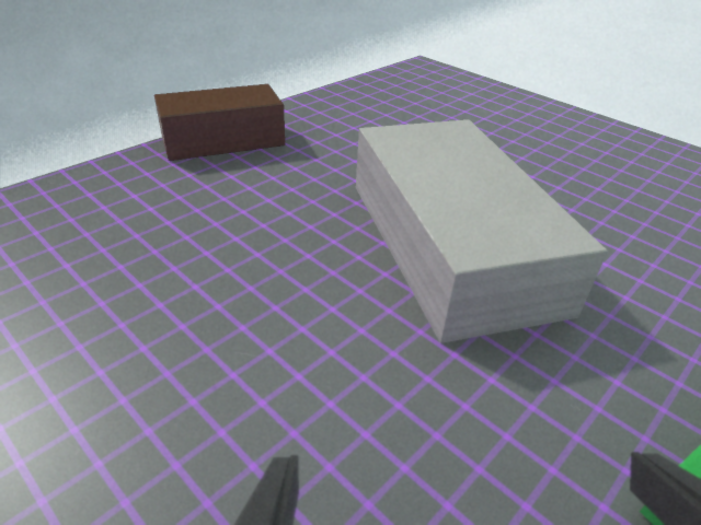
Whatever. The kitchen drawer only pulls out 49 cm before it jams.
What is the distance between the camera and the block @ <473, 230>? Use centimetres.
About 19.2 cm
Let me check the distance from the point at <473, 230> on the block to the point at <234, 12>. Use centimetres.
About 45.2 cm
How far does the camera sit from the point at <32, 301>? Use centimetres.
About 20.1 cm
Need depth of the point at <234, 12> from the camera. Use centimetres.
About 53.7 cm
